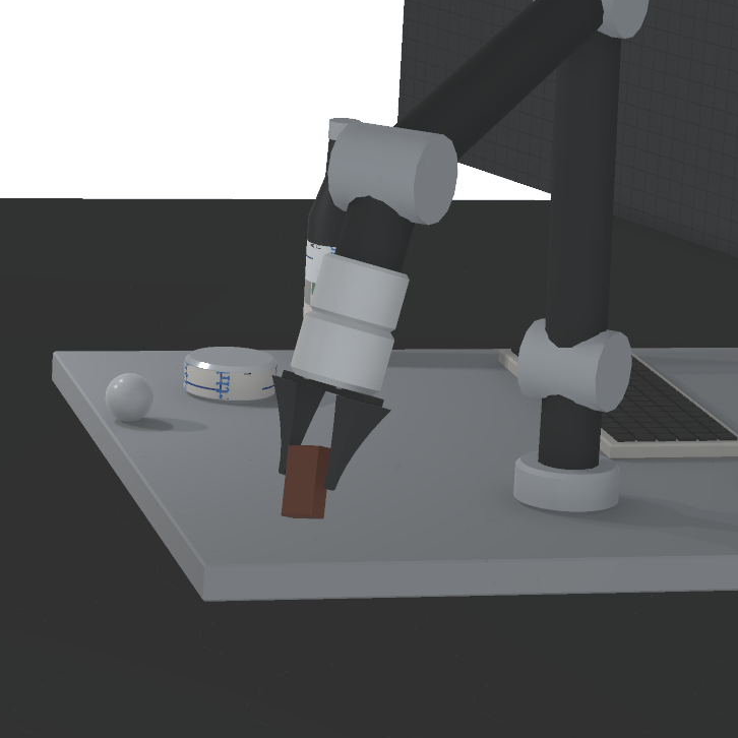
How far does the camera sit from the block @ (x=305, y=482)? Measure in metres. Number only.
3.01

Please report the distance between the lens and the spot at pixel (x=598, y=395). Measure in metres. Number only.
3.35

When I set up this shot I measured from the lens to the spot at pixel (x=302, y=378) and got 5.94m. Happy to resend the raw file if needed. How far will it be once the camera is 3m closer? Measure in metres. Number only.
2.94

